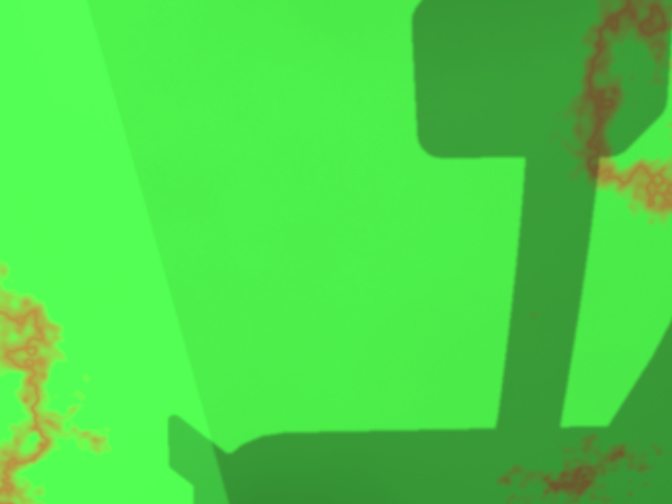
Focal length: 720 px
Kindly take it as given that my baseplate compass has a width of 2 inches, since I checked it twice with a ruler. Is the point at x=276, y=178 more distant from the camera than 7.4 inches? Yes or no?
no
